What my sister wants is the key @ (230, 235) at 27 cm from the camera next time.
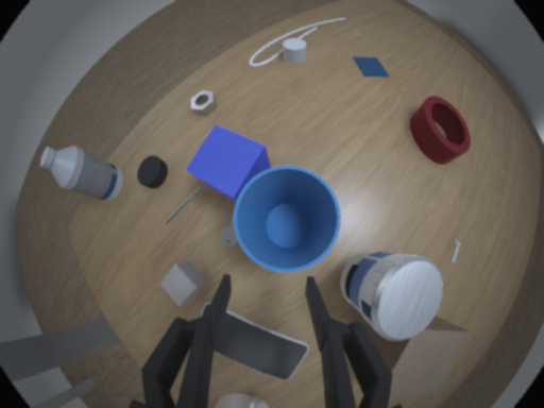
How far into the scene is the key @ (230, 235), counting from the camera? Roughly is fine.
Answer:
The key @ (230, 235) sits about 24 cm away.
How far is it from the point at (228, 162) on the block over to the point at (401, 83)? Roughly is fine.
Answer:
About 35 cm apart.
